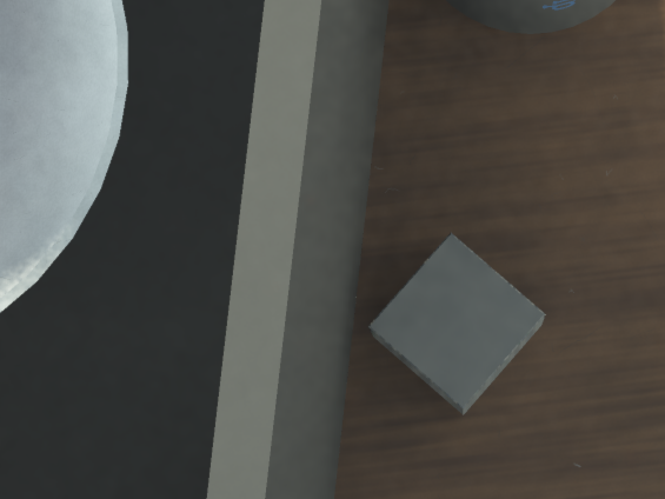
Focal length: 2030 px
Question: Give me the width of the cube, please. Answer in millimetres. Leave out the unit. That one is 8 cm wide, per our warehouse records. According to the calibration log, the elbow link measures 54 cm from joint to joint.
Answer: 80

